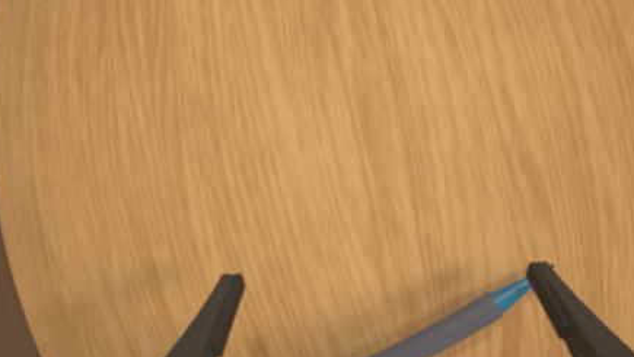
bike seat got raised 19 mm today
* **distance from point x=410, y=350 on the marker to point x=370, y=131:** 92 mm
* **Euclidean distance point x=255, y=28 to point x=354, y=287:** 122 mm
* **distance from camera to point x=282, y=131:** 153 mm
